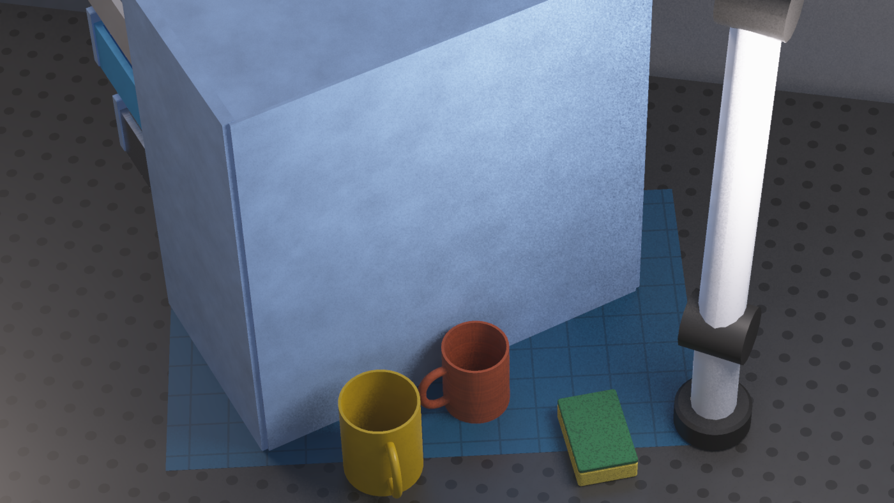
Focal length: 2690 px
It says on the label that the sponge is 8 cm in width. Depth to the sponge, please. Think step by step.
True size = 8.0 cm (from the question)
Edges: (566, 446), (628, 428)
Size in pixels = sqrt((628 - 566)^2 + (446 - 428)^2) = 65 px
Distance from the camera = focal length * true size / size in pixels = 2690 * 8.0 / 65 = 331.1 cm
